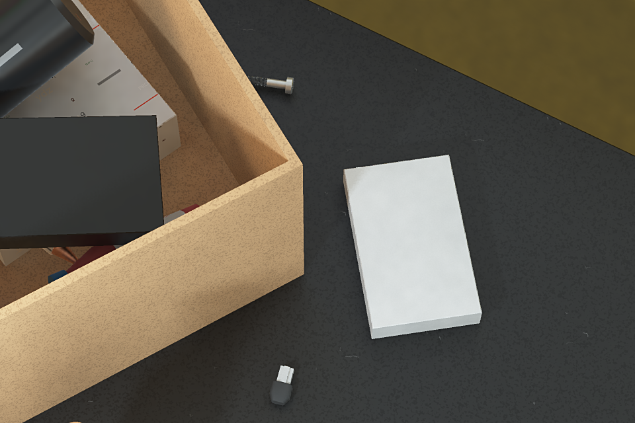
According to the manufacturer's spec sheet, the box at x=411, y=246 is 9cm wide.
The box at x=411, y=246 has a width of 9cm.
